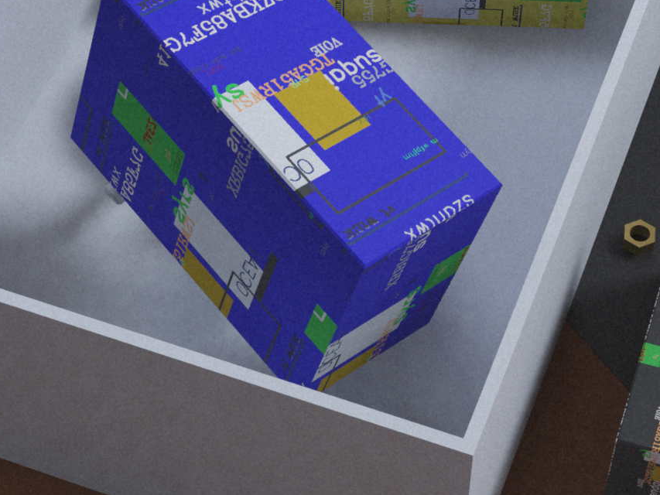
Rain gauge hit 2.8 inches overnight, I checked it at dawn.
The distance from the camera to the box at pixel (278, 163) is 25.7 inches.
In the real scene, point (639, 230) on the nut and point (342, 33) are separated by 7.6 inches, point to point.
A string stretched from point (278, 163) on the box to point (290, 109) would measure 1 inch.
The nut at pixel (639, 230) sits 32.3 inches from the camera.
